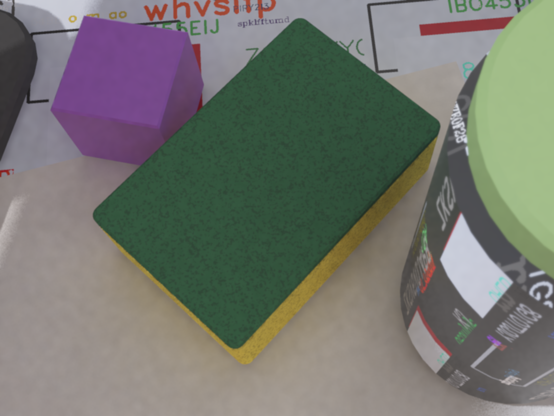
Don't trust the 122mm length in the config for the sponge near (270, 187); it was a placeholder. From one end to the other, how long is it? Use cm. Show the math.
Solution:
Depth ≈ 27.6 cm
Opposite edges: (166, 293), (373, 71)
Apparent span = √((373 − 166)² + (293 − 71)²) = 304 px
Focal length ≈ 770 px
Real span = depth × apparent span ÷ focal length = 27.6 × 304 ÷ 770 = 10.9 cm
